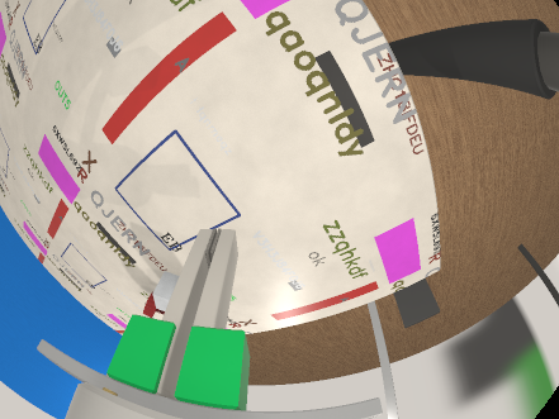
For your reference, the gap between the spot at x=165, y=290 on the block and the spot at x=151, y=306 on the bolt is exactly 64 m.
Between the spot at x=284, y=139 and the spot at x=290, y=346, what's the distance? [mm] About 2758 millimetres
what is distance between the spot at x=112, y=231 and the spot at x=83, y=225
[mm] About 63 millimetres
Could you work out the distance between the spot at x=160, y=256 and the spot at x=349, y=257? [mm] About 210 millimetres
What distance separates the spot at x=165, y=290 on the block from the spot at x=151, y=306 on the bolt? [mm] I think there's been a mix-up: it looks like 64 millimetres, not 64 m.
